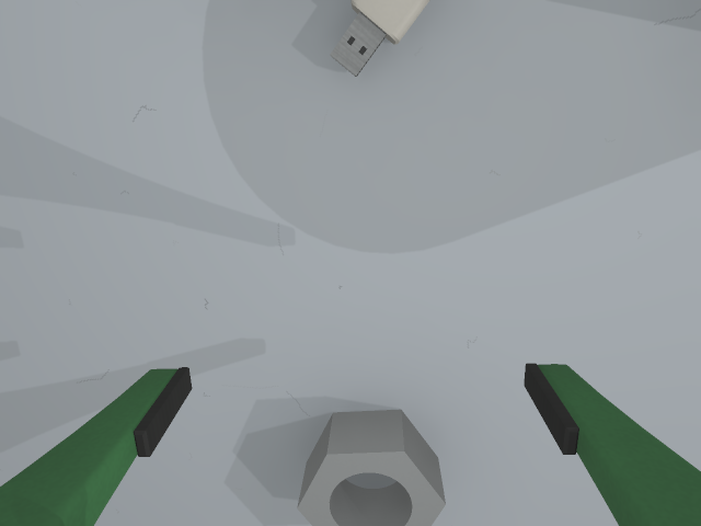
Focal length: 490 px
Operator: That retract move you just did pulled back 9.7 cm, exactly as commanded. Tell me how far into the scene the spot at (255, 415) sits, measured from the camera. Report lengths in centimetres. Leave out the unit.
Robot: 16.3
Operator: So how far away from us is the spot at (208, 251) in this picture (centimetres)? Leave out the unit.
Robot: 14.6
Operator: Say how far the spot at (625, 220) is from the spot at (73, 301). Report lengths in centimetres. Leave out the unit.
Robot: 16.5
